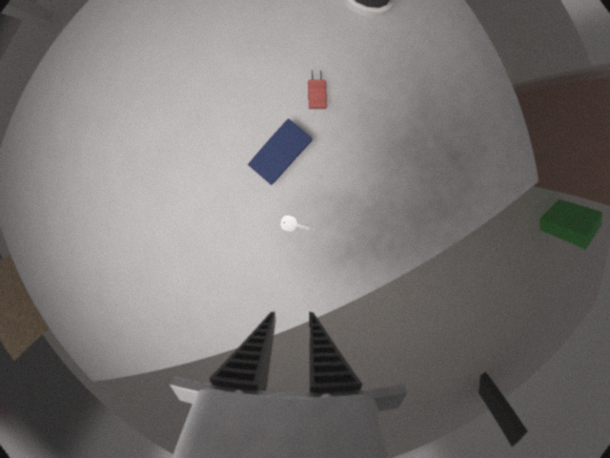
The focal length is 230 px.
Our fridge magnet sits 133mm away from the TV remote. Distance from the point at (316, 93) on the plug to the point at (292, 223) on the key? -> It's about 198mm.
